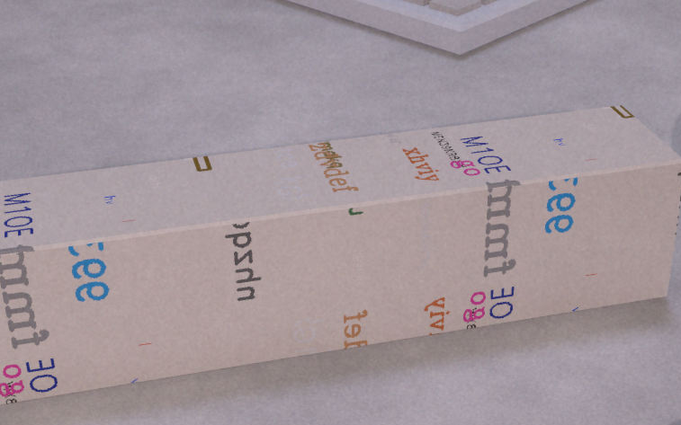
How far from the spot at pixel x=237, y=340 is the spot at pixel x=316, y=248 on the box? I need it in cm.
3.3 cm
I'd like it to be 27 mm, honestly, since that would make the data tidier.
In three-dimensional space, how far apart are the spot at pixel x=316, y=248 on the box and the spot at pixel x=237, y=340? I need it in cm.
3.3 cm
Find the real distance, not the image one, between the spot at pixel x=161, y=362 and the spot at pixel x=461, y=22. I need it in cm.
24.8 cm
